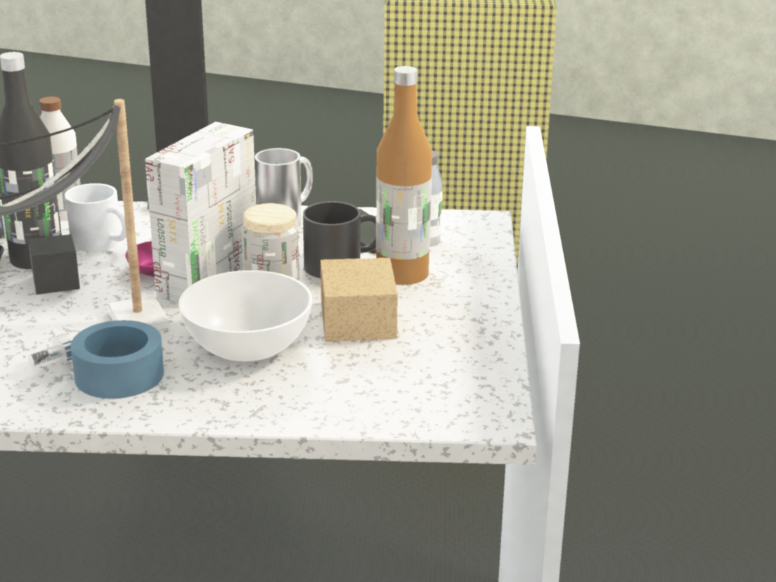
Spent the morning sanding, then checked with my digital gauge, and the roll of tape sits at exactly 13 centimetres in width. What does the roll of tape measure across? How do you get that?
Actual span = 13.0 cm (as stated)
No estimate is needed, so the answer is 13.0 cm.
